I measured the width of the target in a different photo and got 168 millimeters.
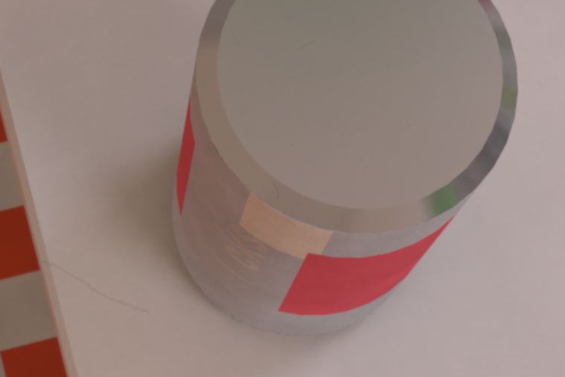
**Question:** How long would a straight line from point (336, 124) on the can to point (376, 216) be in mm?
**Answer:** 20 millimeters

